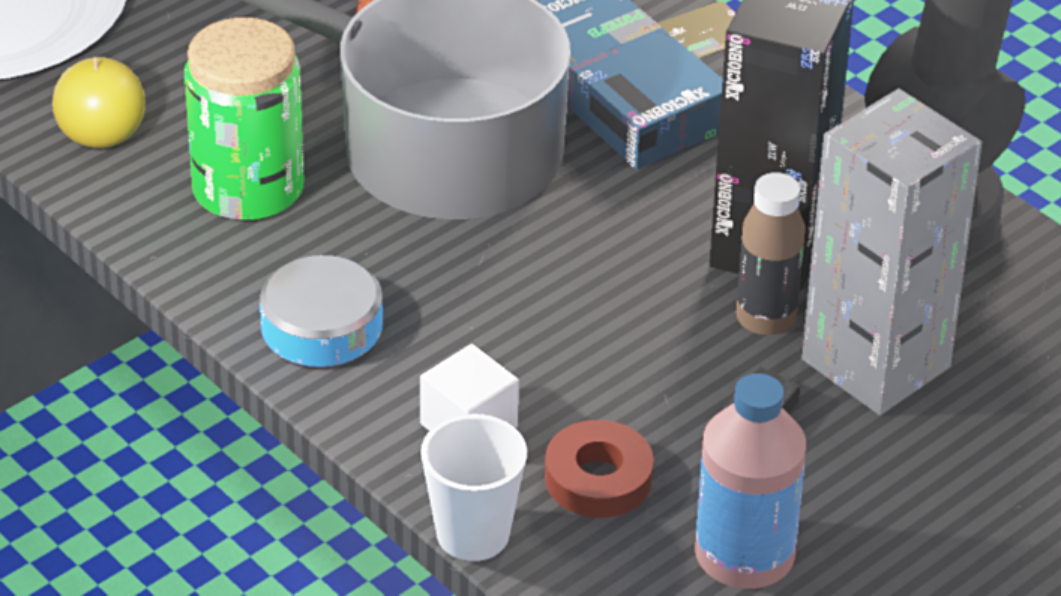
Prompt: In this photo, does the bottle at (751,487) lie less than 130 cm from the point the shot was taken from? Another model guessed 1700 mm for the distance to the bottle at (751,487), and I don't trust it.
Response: no

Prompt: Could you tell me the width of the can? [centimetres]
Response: 8

